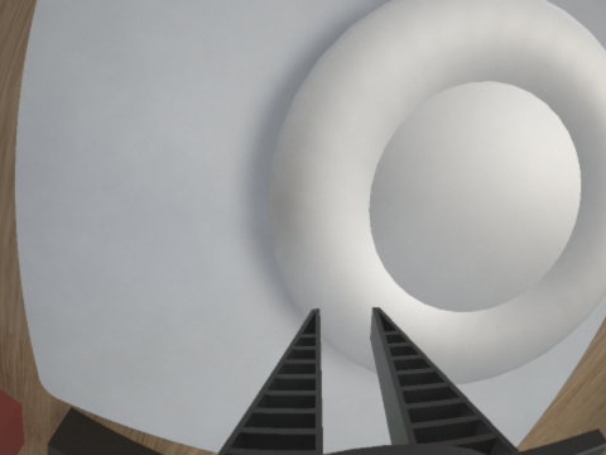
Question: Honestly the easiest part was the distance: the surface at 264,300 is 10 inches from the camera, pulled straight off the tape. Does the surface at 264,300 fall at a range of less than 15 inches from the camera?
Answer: yes

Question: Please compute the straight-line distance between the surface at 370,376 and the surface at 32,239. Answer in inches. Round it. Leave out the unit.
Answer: 12

